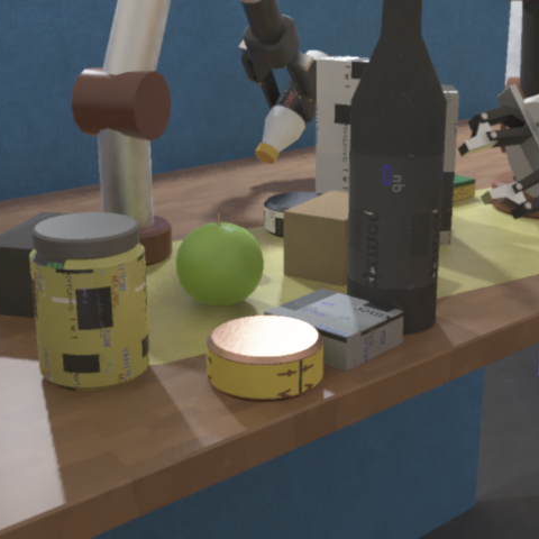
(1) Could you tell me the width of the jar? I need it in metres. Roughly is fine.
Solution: 0.08 m.
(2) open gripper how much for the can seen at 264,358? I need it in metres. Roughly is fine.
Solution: 0.08 m.
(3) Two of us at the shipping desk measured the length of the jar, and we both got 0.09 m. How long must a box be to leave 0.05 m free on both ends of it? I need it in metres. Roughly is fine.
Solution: 0.19 m.
